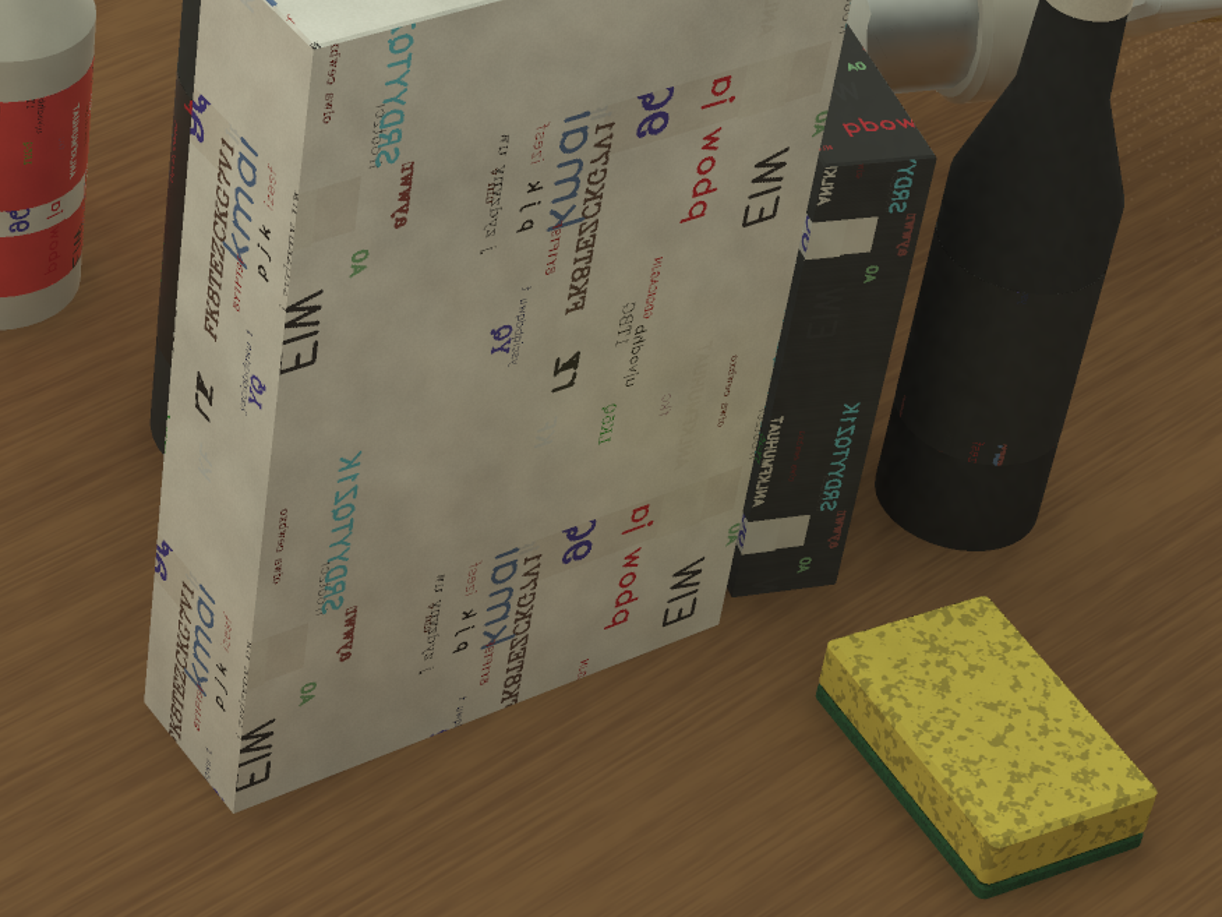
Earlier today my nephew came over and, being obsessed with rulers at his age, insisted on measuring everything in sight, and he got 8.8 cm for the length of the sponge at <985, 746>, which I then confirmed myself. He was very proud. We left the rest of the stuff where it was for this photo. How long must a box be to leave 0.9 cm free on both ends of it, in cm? 10.6 cm.
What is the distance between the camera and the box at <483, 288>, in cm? Around 88.5 cm.
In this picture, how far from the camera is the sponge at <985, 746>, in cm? Around 97.9 cm.
